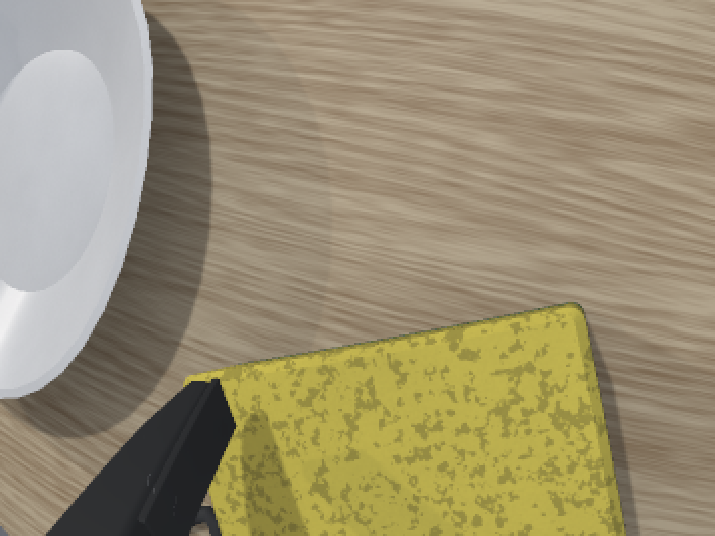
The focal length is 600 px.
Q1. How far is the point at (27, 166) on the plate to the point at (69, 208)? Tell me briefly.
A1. 1.2 in or so.

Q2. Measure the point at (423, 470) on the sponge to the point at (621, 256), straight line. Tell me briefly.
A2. Close to 2.6 in.

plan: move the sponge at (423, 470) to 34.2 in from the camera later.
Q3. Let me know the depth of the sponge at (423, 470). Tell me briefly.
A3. Roughly 4.5 in.

